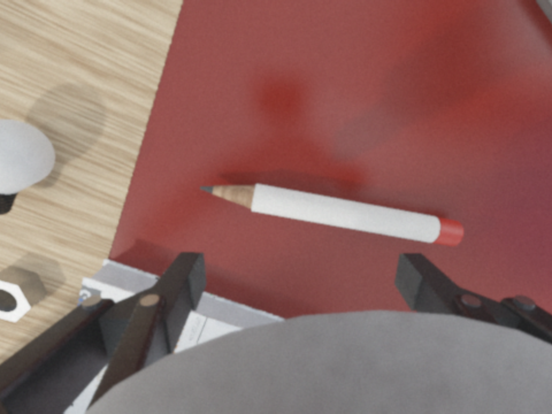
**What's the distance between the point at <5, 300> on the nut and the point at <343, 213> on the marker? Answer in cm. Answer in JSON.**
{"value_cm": 20.1}

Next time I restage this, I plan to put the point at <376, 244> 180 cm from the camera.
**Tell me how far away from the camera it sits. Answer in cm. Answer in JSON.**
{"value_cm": 16.4}

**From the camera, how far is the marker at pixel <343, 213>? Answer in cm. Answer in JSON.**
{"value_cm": 14.4}

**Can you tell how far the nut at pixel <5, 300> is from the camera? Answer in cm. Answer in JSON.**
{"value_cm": 17.3}

